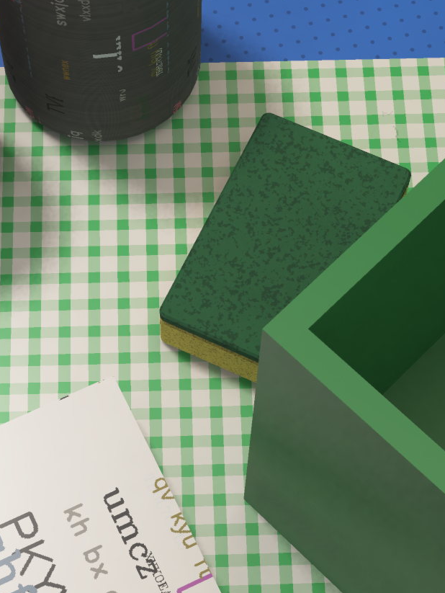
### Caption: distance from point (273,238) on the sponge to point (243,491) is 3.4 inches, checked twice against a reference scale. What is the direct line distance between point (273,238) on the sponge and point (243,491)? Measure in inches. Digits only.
3.4

